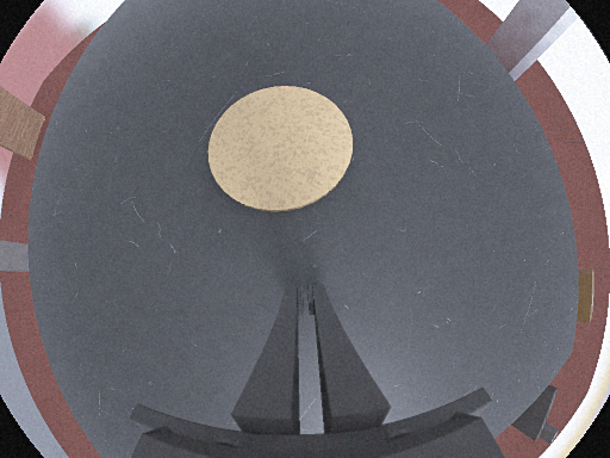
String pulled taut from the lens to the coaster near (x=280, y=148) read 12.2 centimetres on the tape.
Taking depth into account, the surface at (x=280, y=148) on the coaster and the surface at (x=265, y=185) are 2.5 centimetres apart.
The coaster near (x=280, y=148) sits 12.2 centimetres from the camera.
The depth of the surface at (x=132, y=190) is 12.3 centimetres.
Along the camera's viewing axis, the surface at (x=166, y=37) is 15.1 centimetres out.
